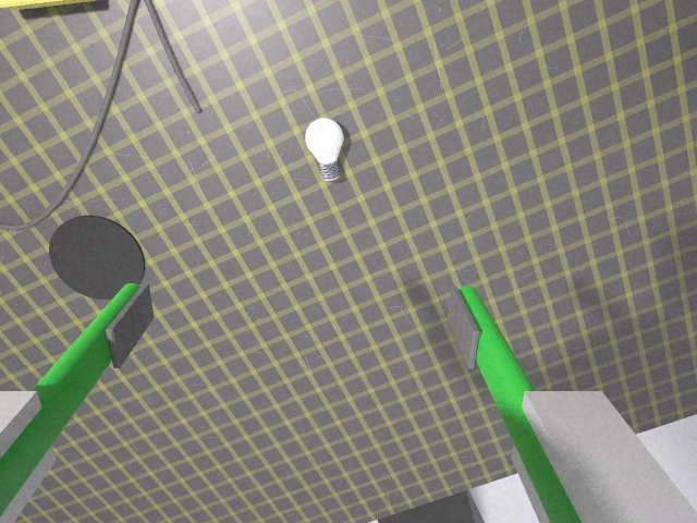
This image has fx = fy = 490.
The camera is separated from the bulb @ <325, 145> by 42.4 centimetres.
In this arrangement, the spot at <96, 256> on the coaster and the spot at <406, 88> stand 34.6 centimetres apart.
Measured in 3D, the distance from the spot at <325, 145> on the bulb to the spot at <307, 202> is 7.3 centimetres.
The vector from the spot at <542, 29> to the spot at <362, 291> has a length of 29.6 centimetres.
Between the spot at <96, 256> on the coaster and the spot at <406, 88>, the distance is 34.6 centimetres.
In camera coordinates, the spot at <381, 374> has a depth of 57.1 centimetres.
